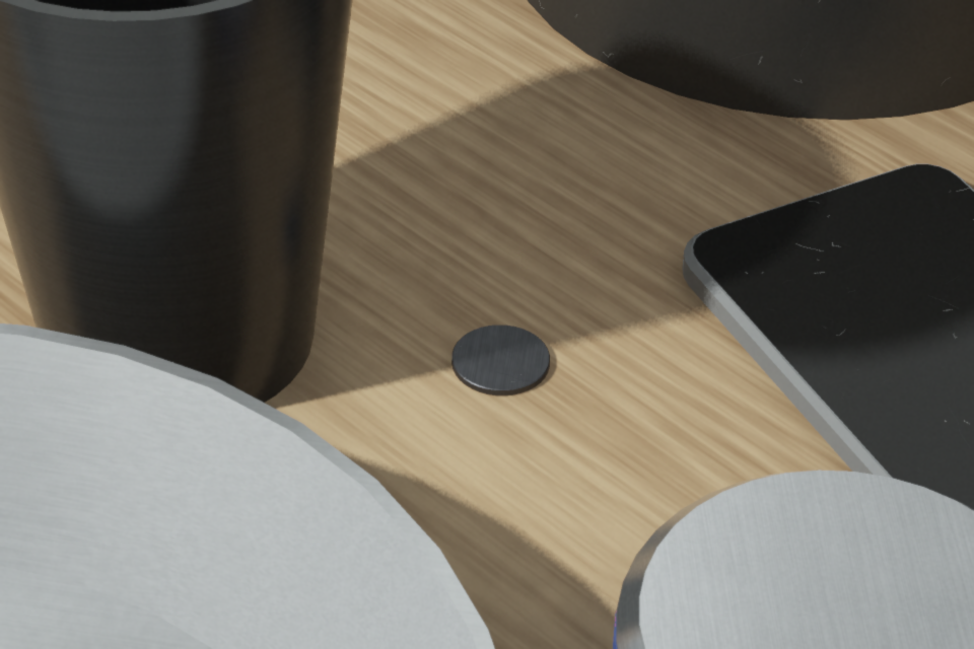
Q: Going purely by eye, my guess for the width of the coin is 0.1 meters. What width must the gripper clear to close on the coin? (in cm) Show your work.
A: Distance: about 53.6 cm
Edges: (451, 360), (549, 360)
Apparent span = 549 - 451 = 98 px
Focal length: about 2420 px
True span = distance * apparent span / focal length = 53.6 * 98 / 2420 = 2.2 cm
